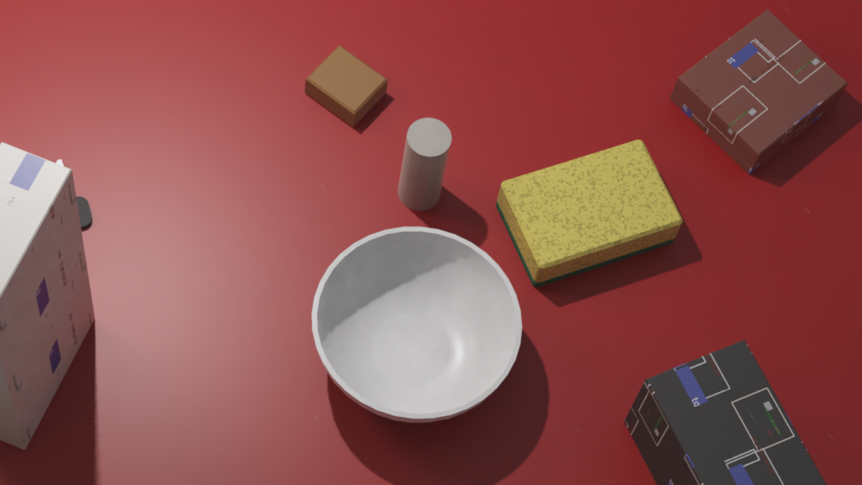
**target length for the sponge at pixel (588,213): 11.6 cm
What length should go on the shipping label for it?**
That's around 10.1 cm.

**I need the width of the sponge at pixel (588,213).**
I'd put it at 6.8 cm.

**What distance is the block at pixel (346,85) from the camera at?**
Estimated at 117.9 cm.

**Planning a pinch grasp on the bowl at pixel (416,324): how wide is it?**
Around 12.2 cm across.

